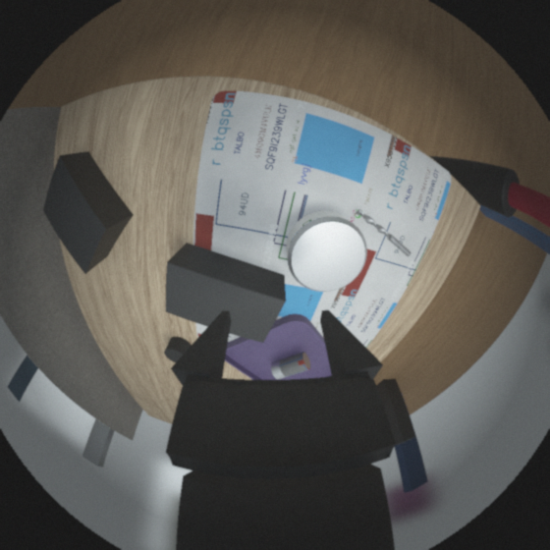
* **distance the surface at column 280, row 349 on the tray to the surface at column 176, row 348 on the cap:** 7 inches
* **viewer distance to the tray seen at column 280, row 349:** 12.2 inches
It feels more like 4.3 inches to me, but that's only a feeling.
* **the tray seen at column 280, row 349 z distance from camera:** 12.2 inches
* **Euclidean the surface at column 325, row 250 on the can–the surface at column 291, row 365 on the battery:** 8.1 inches
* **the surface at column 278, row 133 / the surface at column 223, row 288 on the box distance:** 6.5 inches
